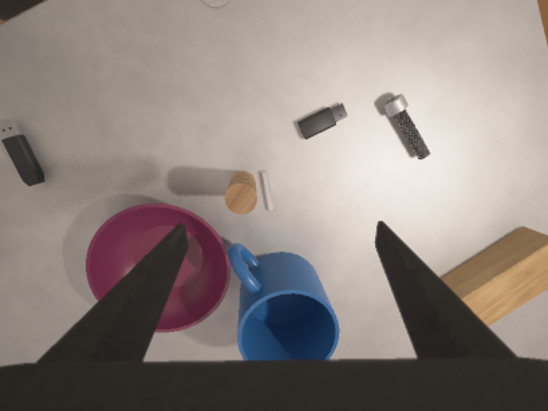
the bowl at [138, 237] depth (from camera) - 12 in.
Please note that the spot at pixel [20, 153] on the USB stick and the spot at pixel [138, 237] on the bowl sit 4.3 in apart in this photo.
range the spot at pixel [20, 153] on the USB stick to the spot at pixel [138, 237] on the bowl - 4.3 in.
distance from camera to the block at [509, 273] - 11.8 in.
